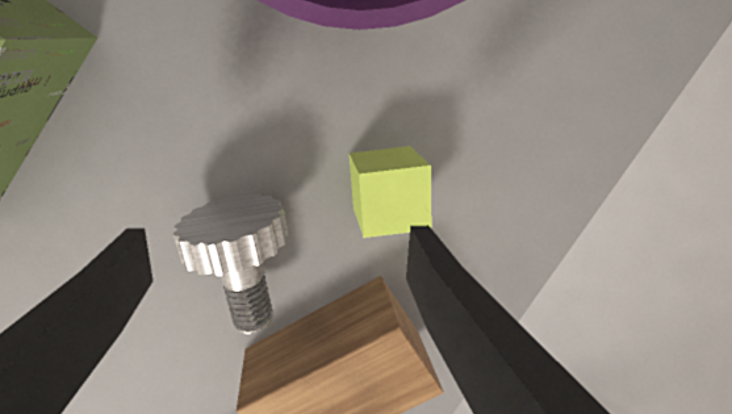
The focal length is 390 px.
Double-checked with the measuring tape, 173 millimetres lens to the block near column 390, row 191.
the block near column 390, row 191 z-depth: 173 millimetres
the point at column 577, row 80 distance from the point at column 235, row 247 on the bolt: 177 millimetres
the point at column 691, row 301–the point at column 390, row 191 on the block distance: 1704 millimetres
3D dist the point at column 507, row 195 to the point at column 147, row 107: 187 millimetres
